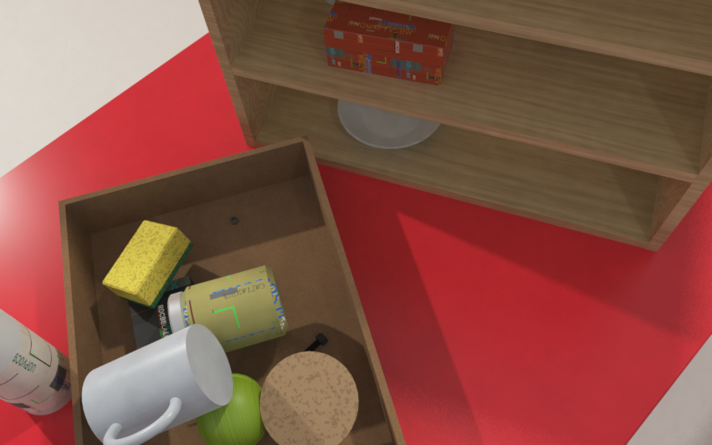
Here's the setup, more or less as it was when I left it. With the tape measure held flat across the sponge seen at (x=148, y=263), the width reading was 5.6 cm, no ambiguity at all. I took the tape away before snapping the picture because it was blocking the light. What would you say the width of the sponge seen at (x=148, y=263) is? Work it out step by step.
True size ≈ 5.6 cm (as stated)
No estimate is needed, so the answer is 5.6 cm.
